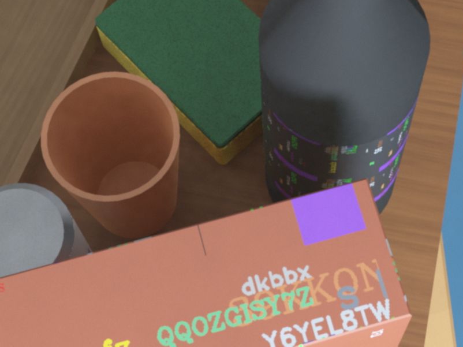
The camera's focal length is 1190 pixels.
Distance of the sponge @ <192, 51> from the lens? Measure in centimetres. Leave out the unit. 68.9
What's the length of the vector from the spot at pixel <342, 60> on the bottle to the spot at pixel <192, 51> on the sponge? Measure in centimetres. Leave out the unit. 21.6
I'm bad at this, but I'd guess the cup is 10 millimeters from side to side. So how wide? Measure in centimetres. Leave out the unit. 6.8
